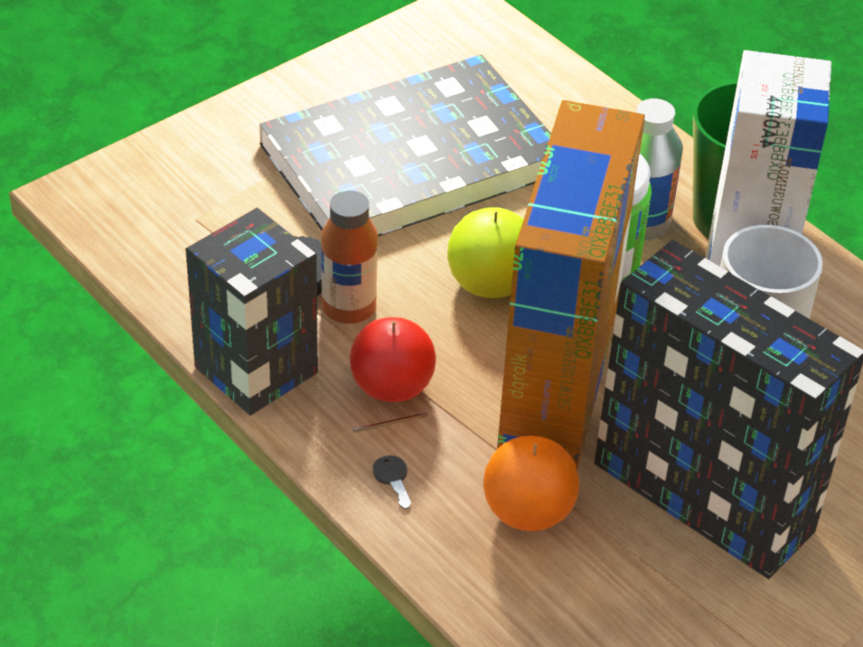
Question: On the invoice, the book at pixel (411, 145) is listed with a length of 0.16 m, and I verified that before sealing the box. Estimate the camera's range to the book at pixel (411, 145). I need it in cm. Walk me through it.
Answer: Real span ≈ 16.0 cm (as stated)
Edge pixels: (291, 188), (532, 112)
Span in the image = √((532 - 291)² + (188 - 112)²) = 253 px
Focal length ≈ 1950 px
Distance from the camera = focal length × real span / span in the image = 1950 × 16.0 / 253 = 123.3 cm
